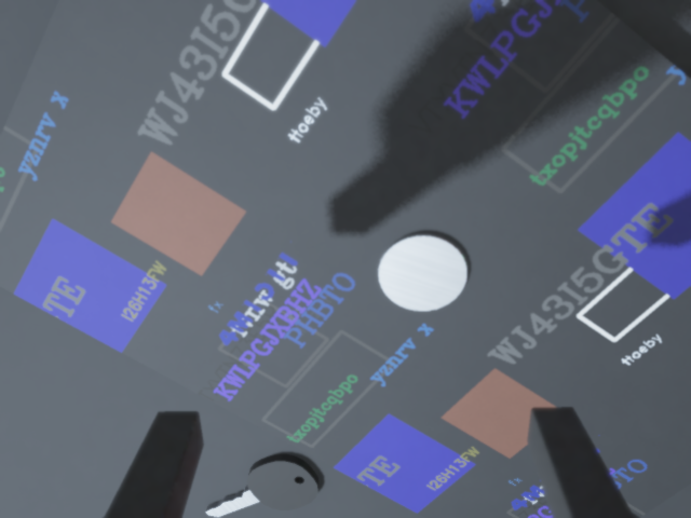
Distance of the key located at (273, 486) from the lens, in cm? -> 25.4 cm
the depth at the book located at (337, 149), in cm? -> 17.7 cm
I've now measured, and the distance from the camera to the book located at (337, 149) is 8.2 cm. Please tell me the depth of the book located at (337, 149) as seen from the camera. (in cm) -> 8.2 cm
